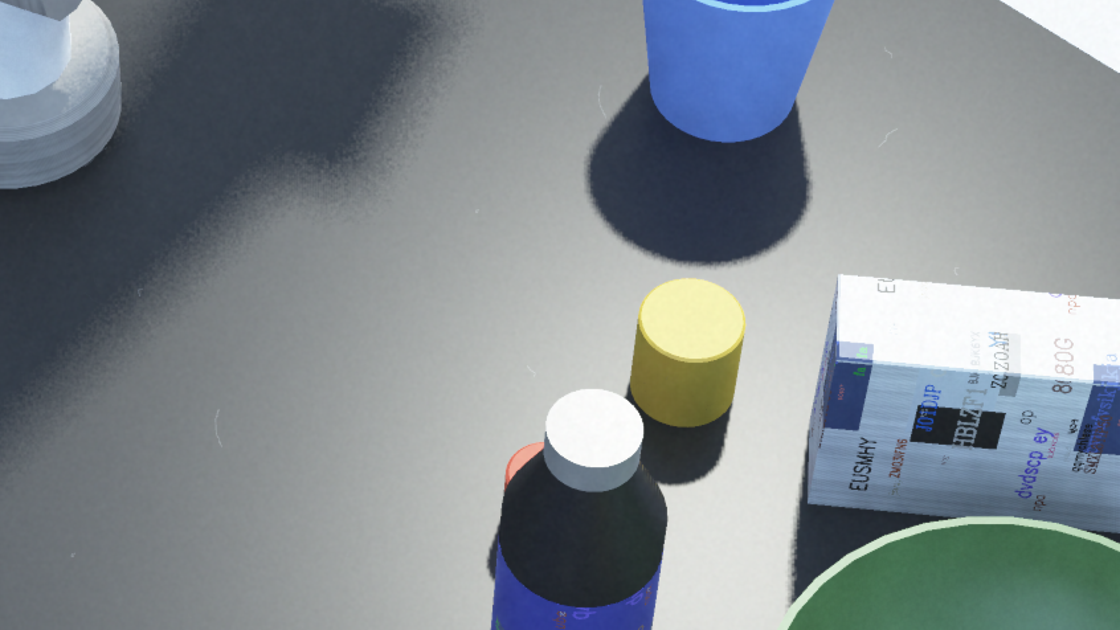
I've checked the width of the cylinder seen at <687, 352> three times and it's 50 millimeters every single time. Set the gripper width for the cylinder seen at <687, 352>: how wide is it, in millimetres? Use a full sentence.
The width across the cylinder seen at <687, 352> works out to 50 millimeters.
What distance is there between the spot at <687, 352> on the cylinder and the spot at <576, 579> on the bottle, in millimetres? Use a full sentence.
The direct distance between the spot at <687, 352> on the cylinder and the spot at <576, 579> on the bottle works out to 216 millimeters.
